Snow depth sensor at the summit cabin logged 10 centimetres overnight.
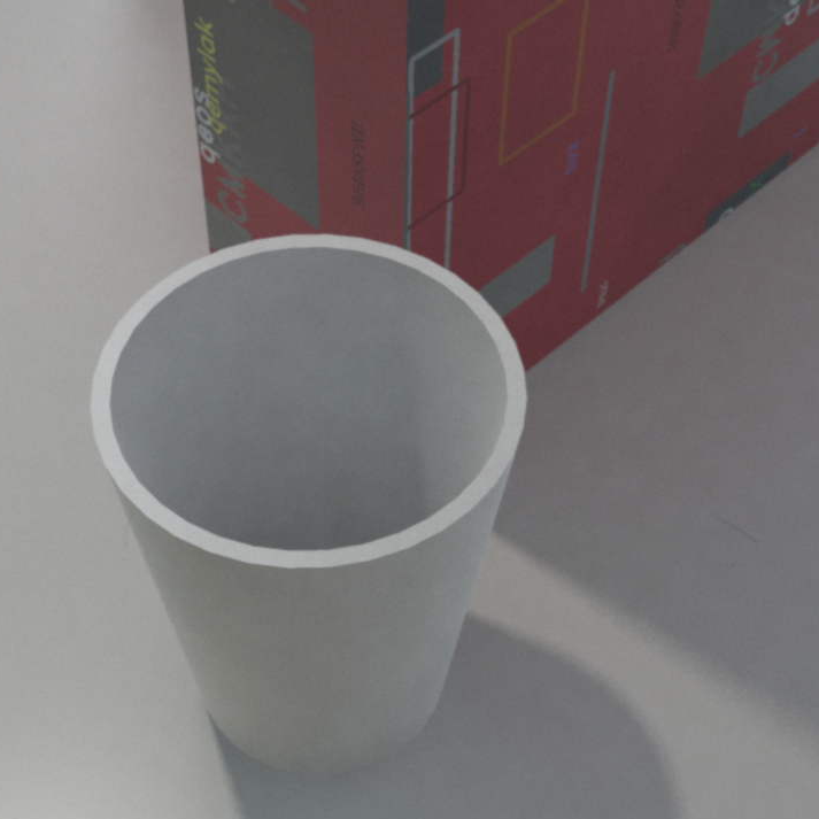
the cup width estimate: 7 centimetres
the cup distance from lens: 33 centimetres
